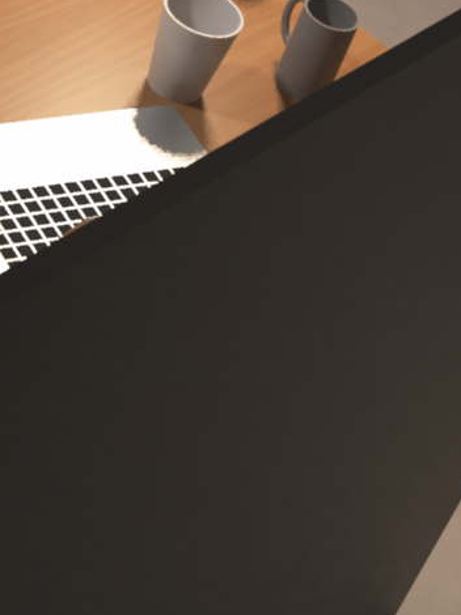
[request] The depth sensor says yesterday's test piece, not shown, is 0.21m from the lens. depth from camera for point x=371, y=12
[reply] 4.26m
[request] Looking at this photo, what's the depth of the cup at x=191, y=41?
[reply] 2.53m
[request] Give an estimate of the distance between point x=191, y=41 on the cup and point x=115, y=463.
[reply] 0.84m
